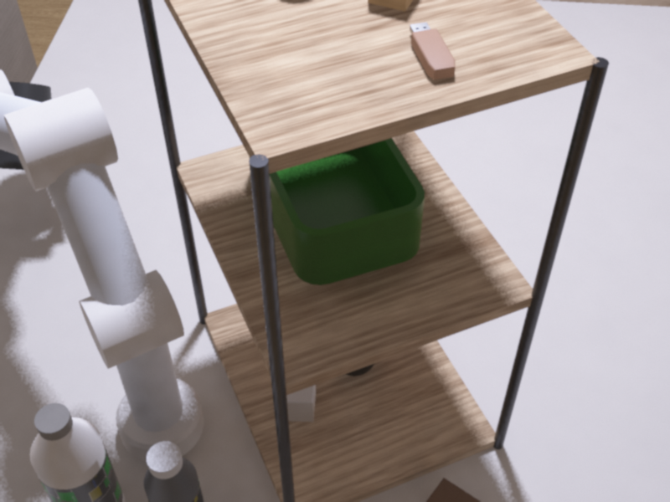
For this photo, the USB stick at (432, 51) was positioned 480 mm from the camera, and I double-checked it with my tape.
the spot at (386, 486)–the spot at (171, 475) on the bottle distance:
200 mm
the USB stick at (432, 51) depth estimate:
480 mm
